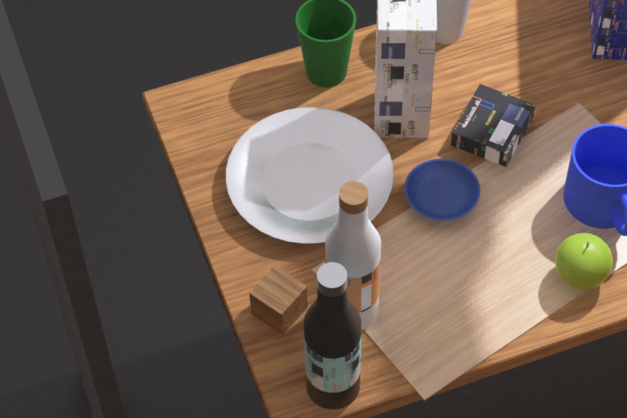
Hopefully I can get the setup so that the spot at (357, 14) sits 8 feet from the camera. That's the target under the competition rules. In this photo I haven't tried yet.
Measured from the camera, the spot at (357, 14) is 9 feet away.
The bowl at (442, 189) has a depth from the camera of 6 feet.
